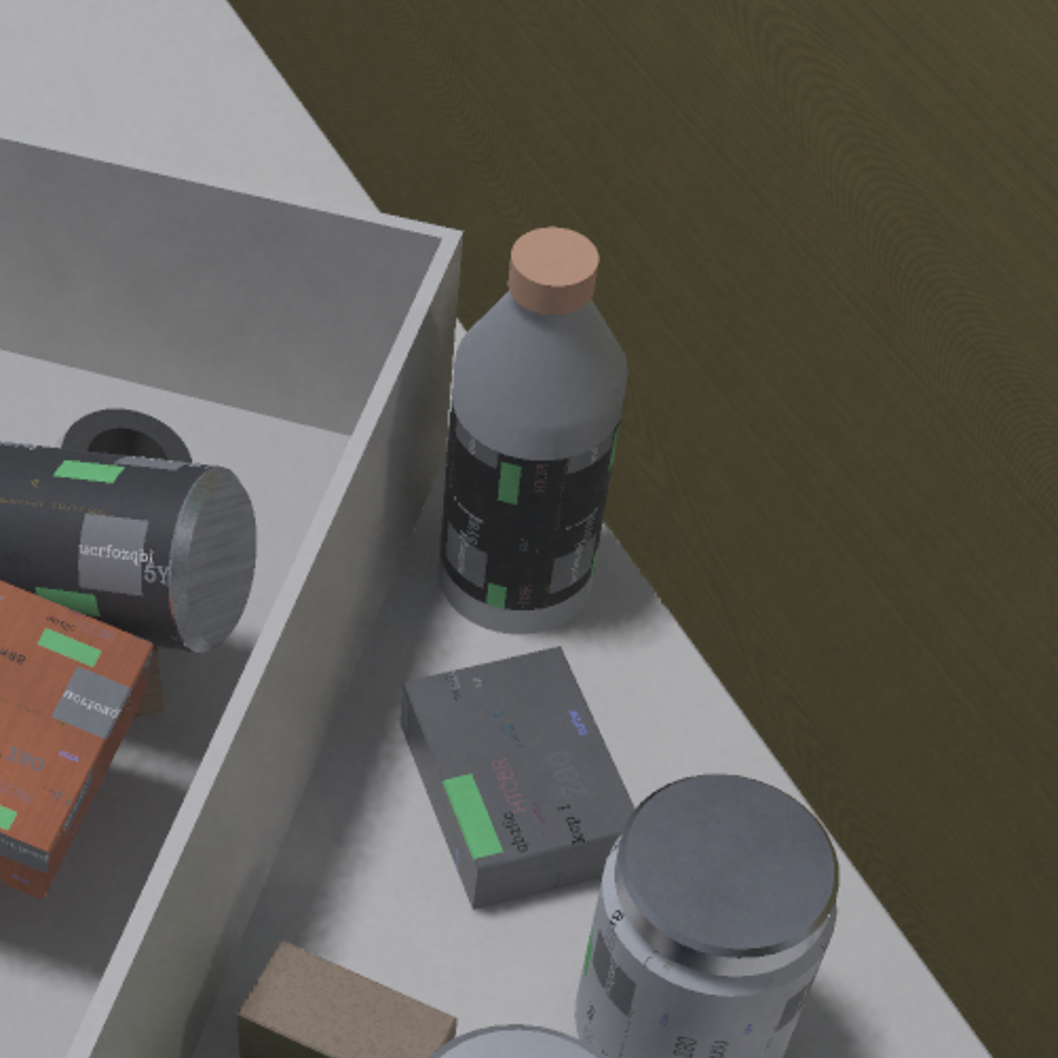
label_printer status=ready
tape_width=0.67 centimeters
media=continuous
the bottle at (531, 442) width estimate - 6 centimeters
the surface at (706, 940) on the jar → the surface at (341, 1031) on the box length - 13 centimeters
